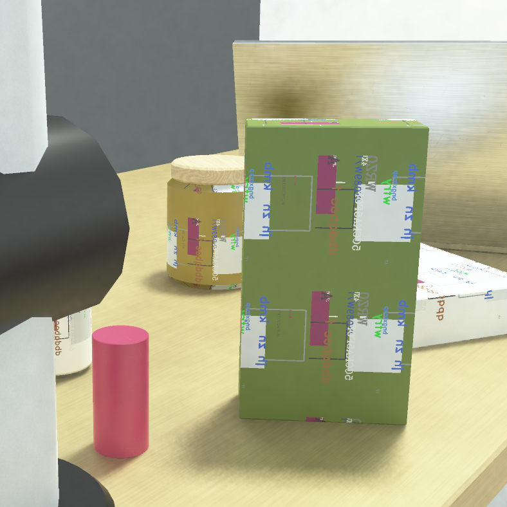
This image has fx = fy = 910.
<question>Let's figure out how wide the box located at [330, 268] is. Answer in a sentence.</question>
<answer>In reality, the box located at [330, 268] is 9.7cm wide.</answer>
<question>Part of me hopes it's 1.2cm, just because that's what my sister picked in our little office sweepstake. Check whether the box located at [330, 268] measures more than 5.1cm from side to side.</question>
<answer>Yes</answer>
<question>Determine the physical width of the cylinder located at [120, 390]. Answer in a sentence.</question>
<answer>For the cylinder located at [120, 390], the width is 3cm.</answer>
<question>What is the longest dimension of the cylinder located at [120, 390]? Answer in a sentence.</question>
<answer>The longest visible dimension of the cylinder located at [120, 390] is 7.1cm.</answer>
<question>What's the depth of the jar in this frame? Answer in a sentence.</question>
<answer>The range from the camera to the jar is 77.9cm.</answer>
